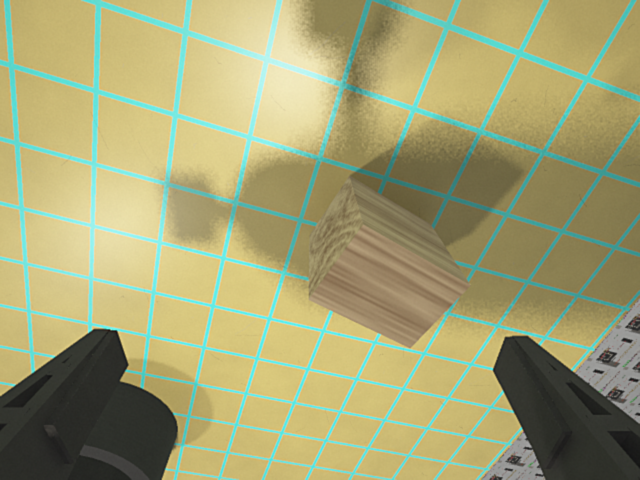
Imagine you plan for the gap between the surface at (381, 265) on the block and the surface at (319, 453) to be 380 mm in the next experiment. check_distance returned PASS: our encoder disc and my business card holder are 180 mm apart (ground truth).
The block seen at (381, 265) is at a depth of 152 mm.
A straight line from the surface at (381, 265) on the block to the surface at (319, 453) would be 233 mm long.
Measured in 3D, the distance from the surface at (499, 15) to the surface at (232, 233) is 169 mm.
